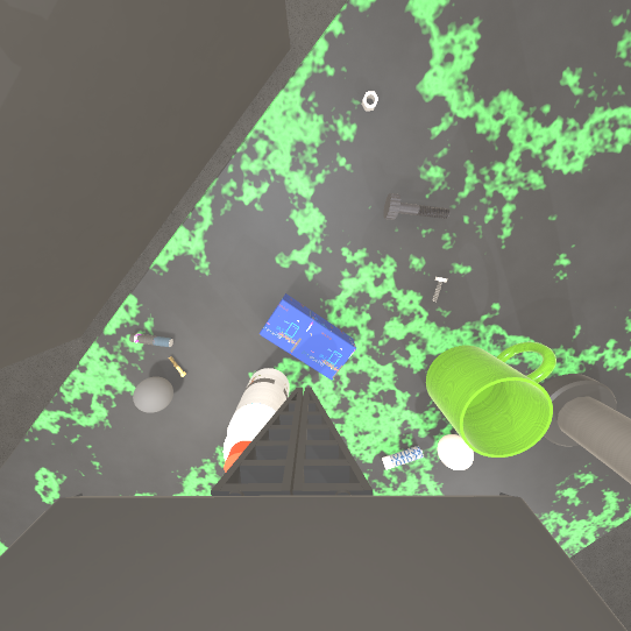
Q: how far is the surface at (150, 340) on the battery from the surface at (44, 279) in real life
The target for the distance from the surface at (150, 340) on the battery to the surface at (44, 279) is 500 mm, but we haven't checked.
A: roughly 646 mm
